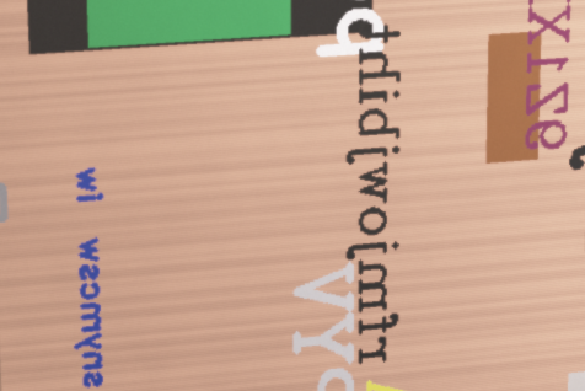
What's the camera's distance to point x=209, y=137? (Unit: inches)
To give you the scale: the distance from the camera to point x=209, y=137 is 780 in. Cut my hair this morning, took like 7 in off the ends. That 780 in doesn't fit this picture. I'd estimate 21.2 in.
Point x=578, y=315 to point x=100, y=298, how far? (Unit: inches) 4.9 in
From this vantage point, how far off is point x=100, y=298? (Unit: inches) 21.4 in
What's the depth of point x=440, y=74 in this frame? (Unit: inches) 21.7 in
